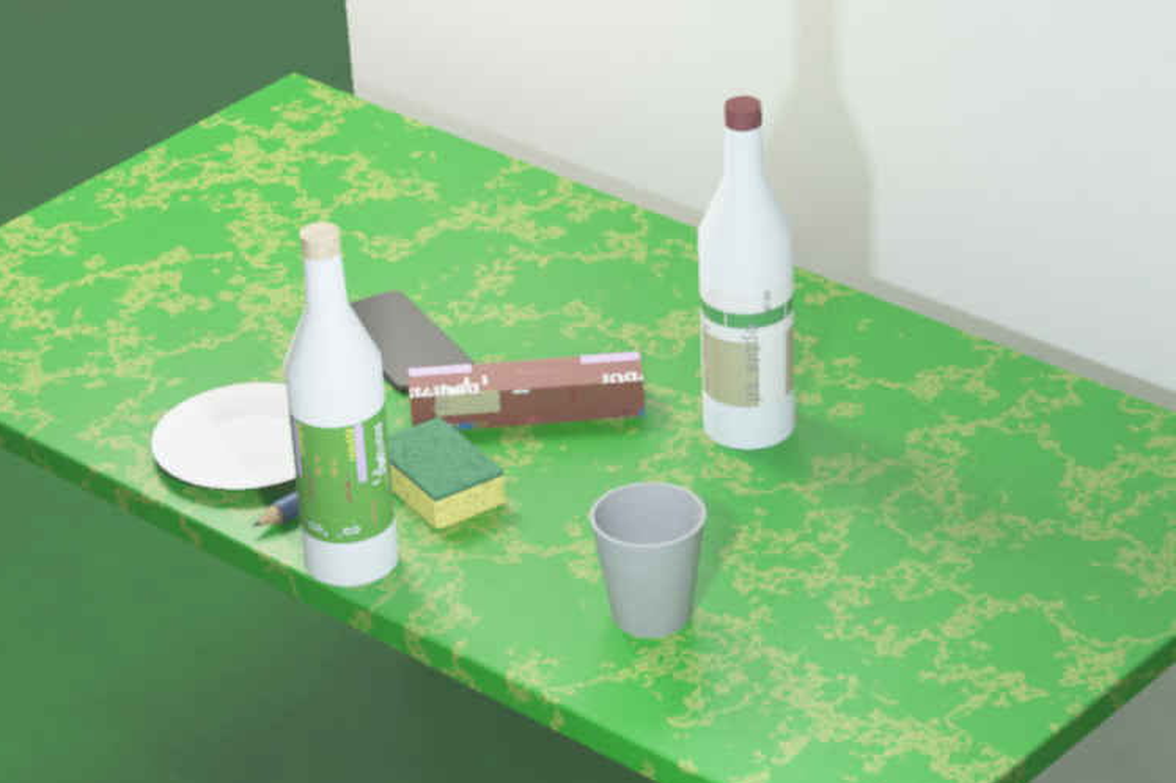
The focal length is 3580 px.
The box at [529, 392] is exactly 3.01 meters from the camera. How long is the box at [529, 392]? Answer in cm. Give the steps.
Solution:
Distance from the camera = 301.0 cm (from the question)
Opposite edges: (411, 401), (643, 383)
Size in pixels = sqrt((643 - 411)^2 + (401 - 383)^2) = 233 px
Real size = distance from the camera * size in pixels / focal length = 301.0 * 233 / 3580 = 19.6 cm
